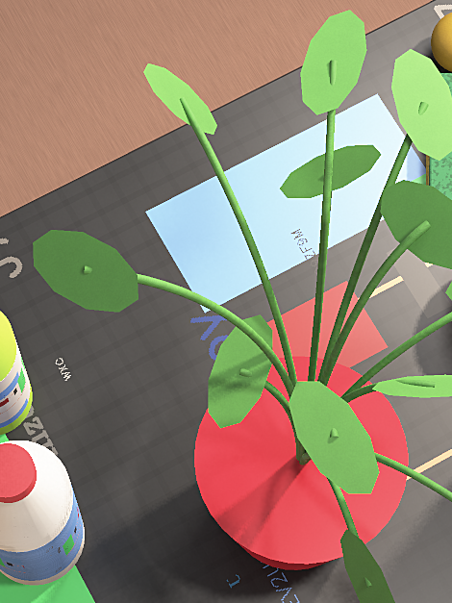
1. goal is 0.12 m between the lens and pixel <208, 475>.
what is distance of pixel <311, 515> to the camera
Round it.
About 1 m.
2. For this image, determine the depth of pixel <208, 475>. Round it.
About 1.01 m.
